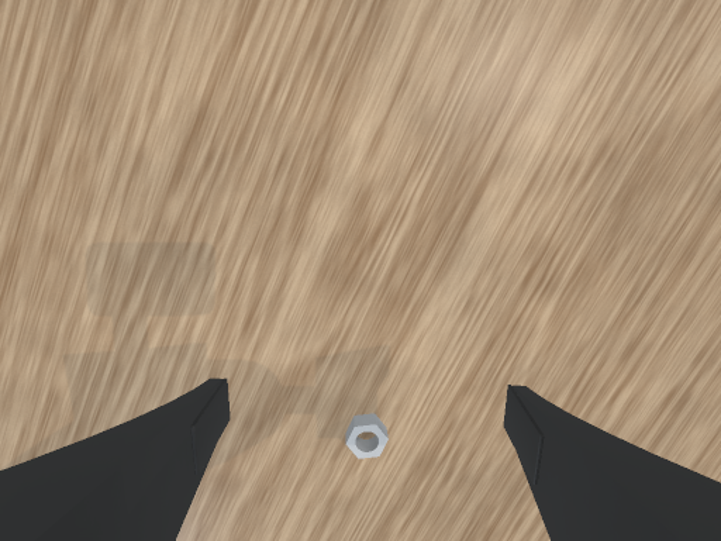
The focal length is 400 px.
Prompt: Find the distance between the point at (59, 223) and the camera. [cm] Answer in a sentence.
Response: I'd say 18.8cm.

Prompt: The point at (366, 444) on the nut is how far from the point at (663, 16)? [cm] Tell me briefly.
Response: Approximately 24.5cm.

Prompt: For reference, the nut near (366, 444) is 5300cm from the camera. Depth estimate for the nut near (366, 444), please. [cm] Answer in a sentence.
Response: It looks closer to 21.6cm, so I'd double-check that 5300cm.

